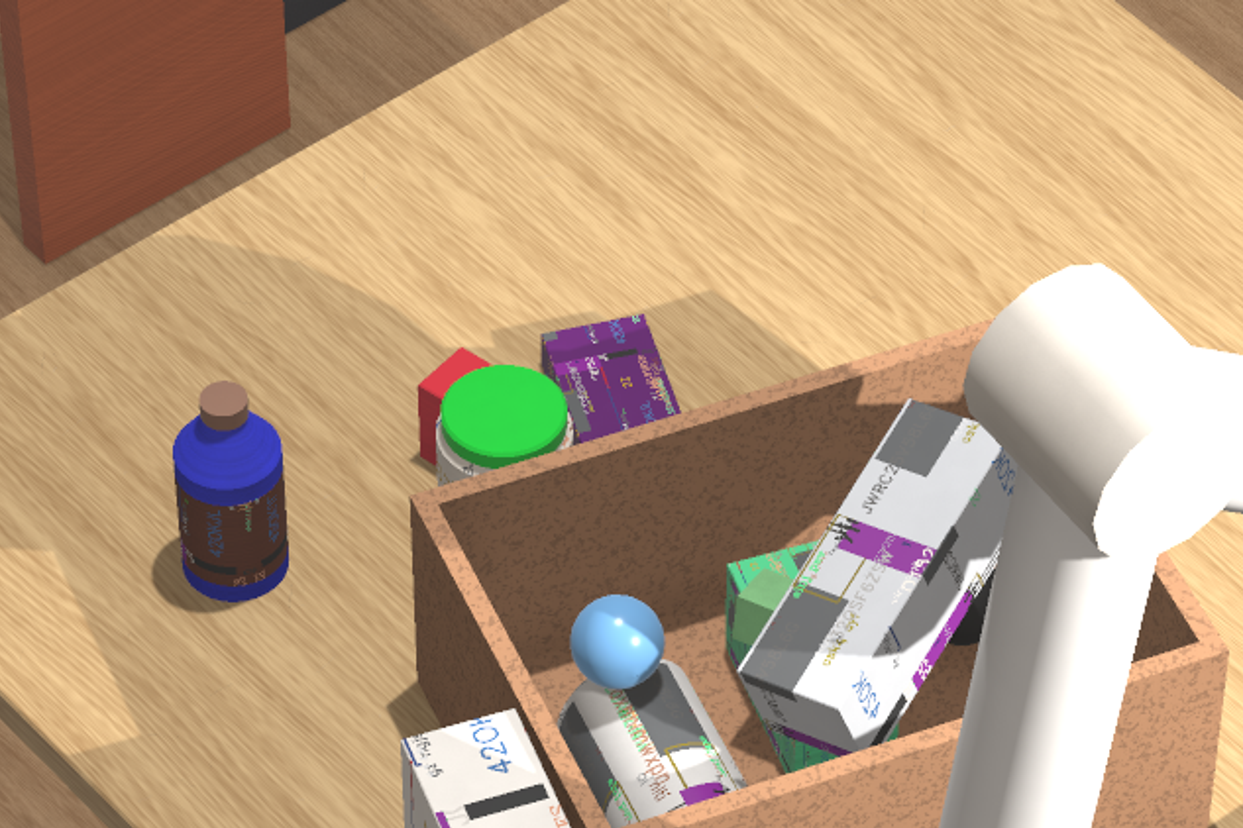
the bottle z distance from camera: 3.68 m
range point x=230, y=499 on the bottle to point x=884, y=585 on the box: 0.44 m
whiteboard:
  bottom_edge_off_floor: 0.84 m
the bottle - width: 0.07 m
